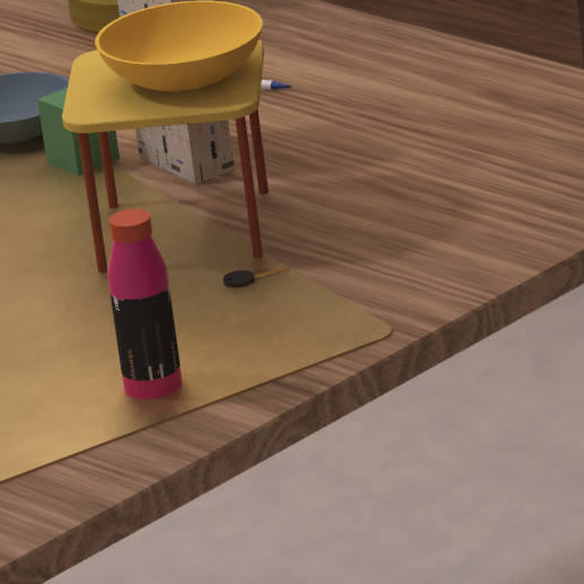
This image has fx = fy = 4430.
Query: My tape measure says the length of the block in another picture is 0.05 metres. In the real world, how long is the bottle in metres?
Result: 0.14
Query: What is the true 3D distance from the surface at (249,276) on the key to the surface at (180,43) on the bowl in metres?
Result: 0.21
